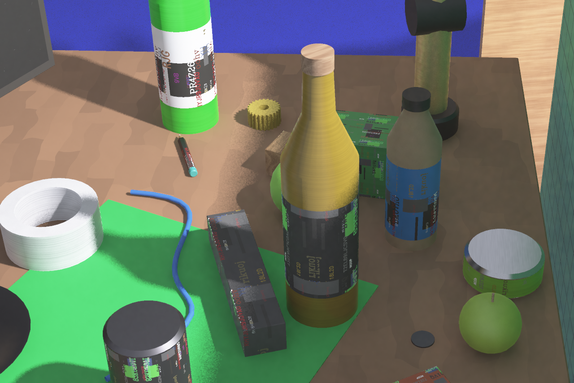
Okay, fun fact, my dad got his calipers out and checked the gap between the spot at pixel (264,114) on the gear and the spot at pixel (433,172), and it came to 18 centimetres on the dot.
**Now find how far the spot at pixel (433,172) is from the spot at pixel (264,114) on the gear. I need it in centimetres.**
It comes to 18 centimetres.

